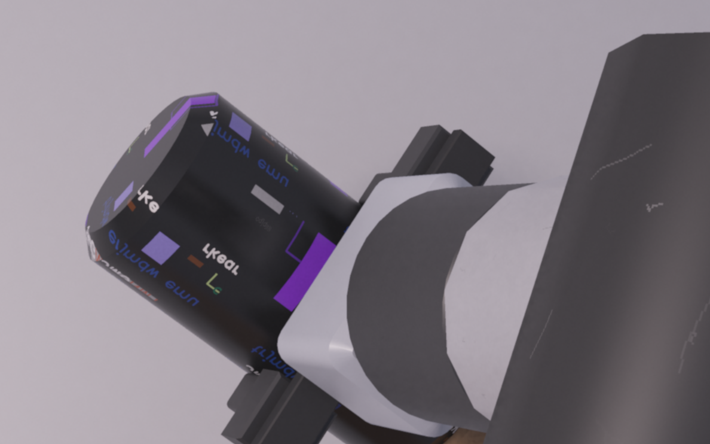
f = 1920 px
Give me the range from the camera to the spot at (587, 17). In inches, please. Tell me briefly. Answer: Roughly 29 in from the viewpoint.
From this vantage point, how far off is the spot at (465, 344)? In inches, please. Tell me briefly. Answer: Close to 17 in.
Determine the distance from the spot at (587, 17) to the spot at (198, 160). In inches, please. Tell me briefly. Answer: Looks like 10 in.
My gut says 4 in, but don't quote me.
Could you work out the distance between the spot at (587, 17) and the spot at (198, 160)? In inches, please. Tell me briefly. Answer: Around 10 in, point to point.
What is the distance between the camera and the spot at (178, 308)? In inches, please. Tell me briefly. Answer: Approximately 22 in.
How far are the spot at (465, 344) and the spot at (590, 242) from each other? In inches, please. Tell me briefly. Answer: 3 in
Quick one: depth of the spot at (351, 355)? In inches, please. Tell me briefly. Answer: Close to 19 in.
